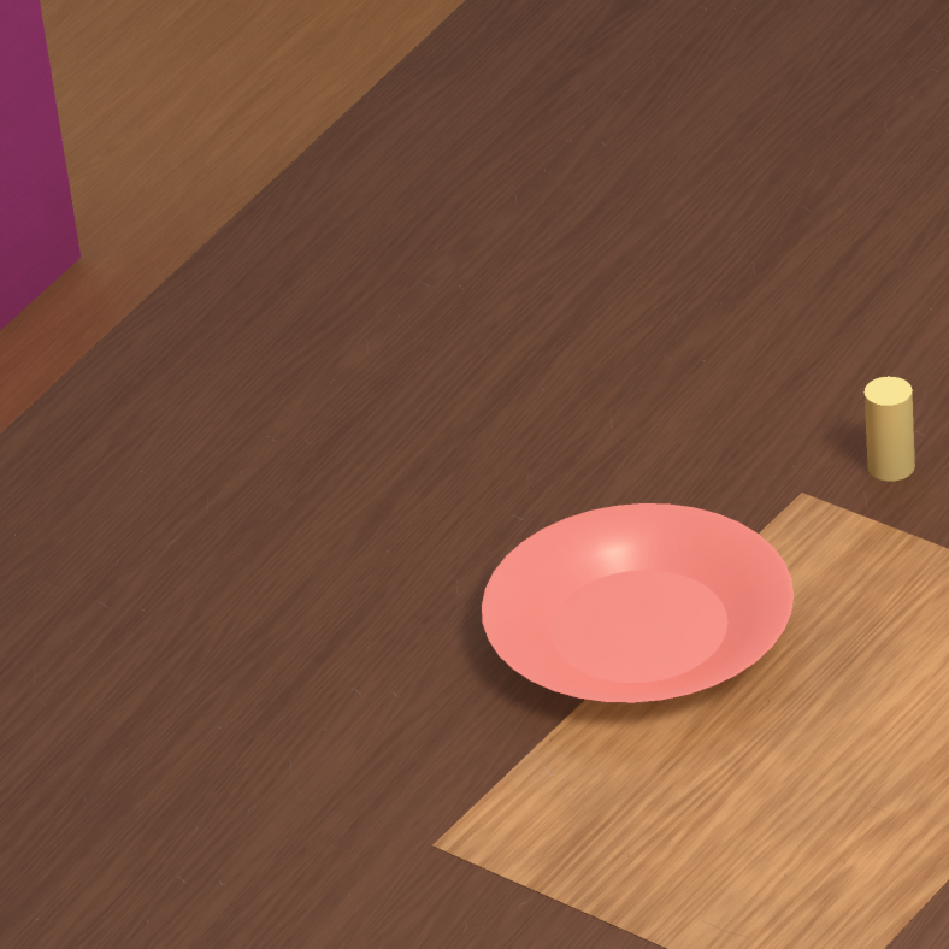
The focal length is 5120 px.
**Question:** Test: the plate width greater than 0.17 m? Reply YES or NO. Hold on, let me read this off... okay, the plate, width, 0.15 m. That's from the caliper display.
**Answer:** NO.

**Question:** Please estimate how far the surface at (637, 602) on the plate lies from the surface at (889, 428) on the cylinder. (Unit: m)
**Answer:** 0.16 m.

